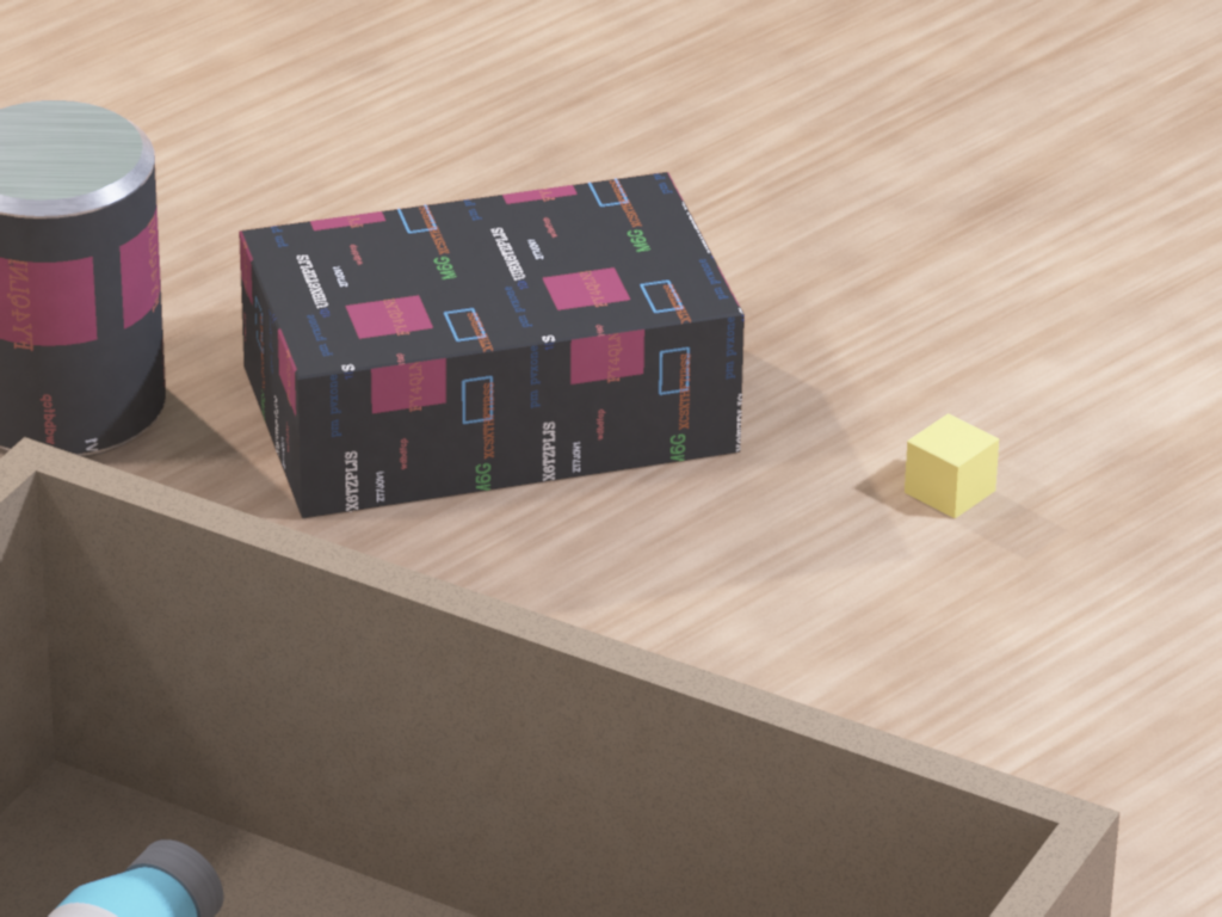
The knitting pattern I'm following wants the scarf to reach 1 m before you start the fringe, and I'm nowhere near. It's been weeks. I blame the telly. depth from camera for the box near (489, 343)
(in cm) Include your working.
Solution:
Physical size ~ 18.4 cm
Endpoints: (249, 377), (740, 307)
Size in the image = sqrt((740 - 249)**2 + (377 - 307)**2) = 496 px
Focal length ~ 5020 px
Distance from the camera = focal length * physical size / size in the image = 5020 * 18.4 / 496 = 186.2 cm
